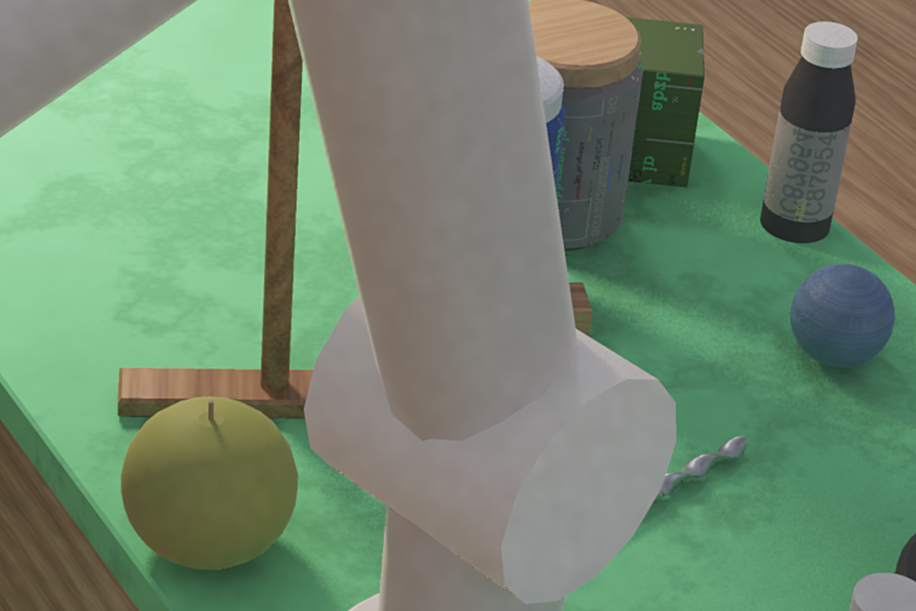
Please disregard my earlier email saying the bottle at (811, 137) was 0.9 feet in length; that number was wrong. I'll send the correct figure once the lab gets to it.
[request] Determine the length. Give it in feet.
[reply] It's about 0.4 feet long.
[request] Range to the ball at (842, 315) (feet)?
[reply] 4.3 feet from the camera.
